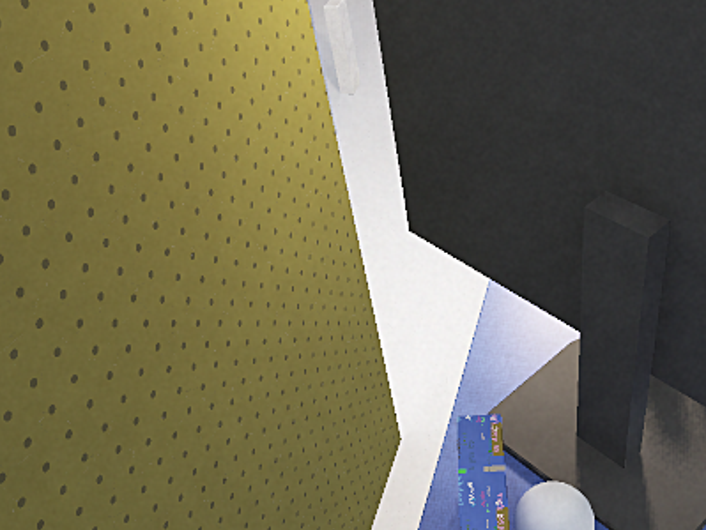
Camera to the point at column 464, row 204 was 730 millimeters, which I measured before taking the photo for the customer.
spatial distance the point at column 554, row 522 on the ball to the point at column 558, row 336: 273 millimeters
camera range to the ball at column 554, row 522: 613 millimeters
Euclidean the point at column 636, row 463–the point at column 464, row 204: 286 millimeters
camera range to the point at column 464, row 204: 730 millimeters
